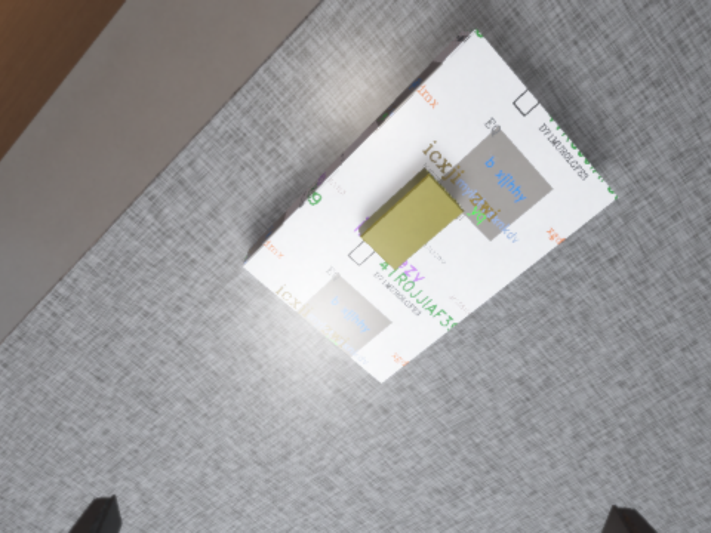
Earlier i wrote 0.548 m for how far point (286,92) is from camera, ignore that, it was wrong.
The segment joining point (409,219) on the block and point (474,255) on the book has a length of 0.066 m.
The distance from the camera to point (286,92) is 0.352 m.
